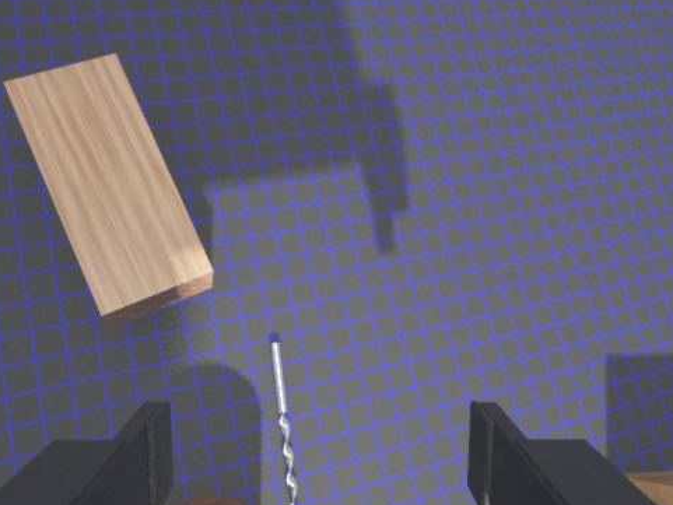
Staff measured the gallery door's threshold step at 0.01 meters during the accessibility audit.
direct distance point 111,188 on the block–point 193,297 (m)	0.051
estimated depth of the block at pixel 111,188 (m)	0.182
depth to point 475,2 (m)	0.282
